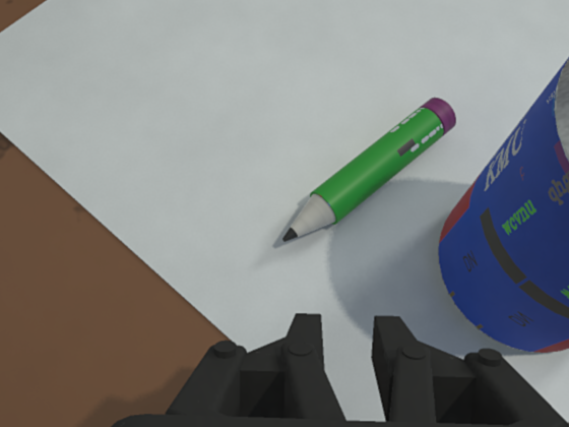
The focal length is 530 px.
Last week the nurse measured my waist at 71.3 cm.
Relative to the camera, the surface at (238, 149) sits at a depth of 24.4 cm.
